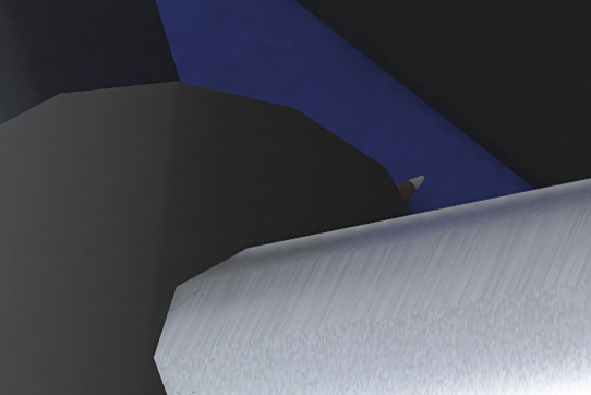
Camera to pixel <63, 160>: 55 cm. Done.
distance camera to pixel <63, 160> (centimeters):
55
